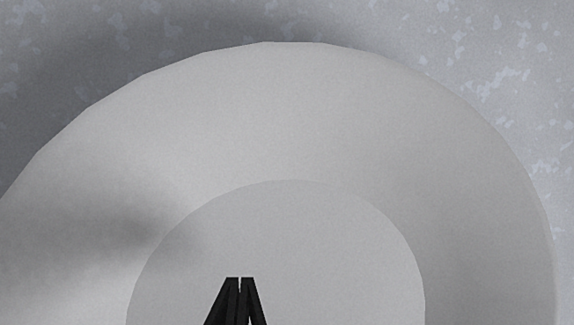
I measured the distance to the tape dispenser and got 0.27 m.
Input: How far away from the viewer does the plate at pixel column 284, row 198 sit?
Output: ~0.143 m
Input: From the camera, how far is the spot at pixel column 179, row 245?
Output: ~0.136 m
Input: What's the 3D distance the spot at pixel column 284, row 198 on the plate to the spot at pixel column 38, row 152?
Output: ~0.077 m
